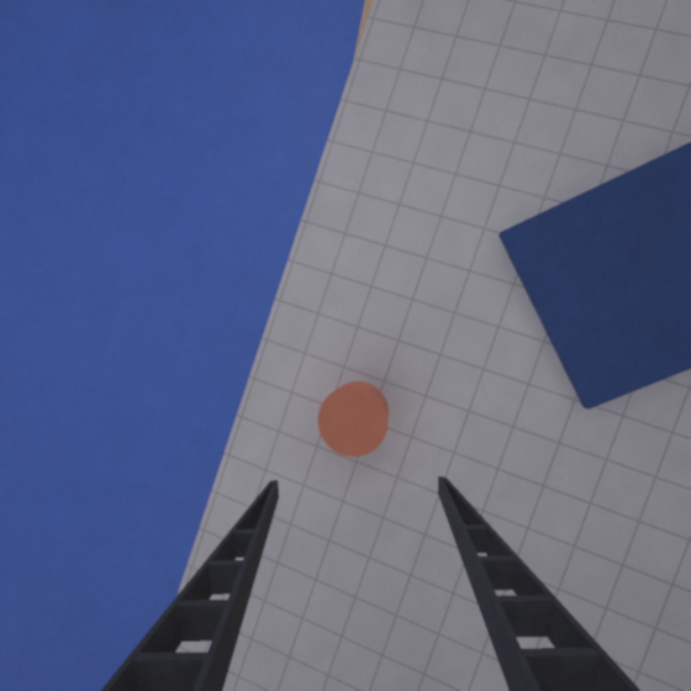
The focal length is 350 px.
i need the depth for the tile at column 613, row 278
18.2 cm.
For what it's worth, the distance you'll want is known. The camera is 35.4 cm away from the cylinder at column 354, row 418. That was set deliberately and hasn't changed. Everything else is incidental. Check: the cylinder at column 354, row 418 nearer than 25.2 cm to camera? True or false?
False.
